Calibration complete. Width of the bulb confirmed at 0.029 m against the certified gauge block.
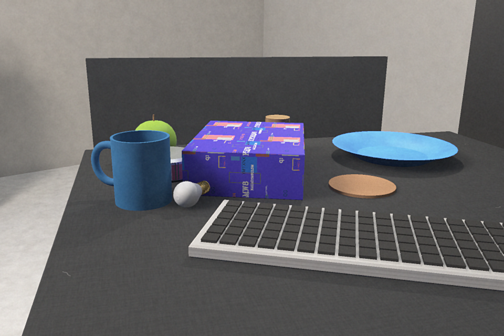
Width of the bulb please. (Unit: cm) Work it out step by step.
Physical size ≈ 2.9 cm (your figure)
Answer: 2.9 cm
